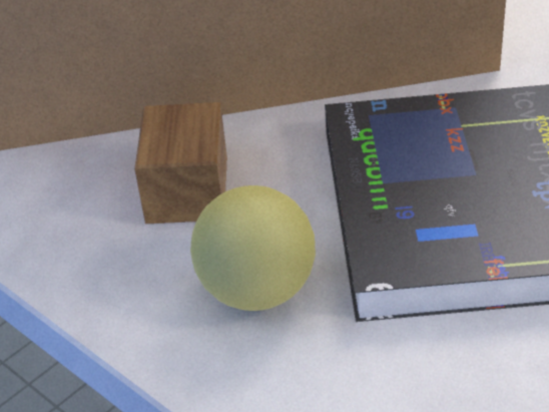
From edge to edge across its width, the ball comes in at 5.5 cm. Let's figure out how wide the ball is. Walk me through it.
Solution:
Actual size = 5.5 cm, as given
No estimate is needed, so the answer is 5.5 cm.
